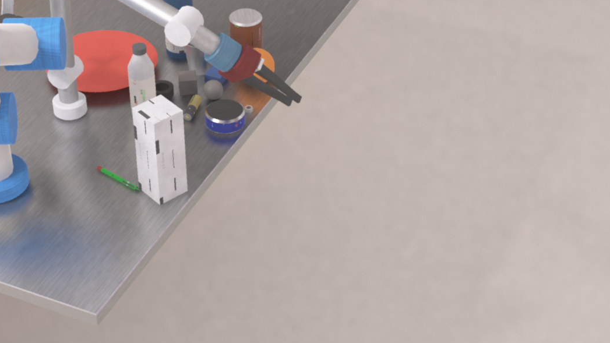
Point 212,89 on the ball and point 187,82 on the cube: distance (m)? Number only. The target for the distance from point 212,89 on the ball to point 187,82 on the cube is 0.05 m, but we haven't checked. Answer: 0.06
